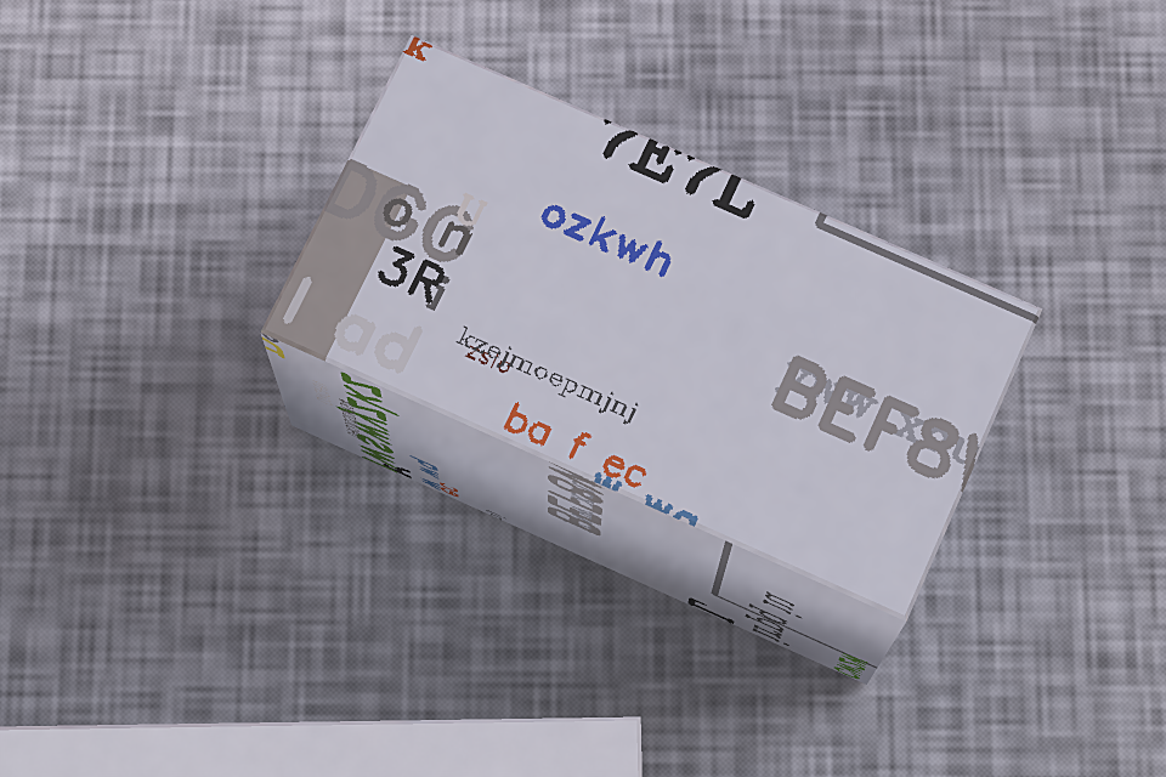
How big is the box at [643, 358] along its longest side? approximately 13.7 cm
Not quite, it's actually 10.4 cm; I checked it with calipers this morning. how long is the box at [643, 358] 10.4 cm
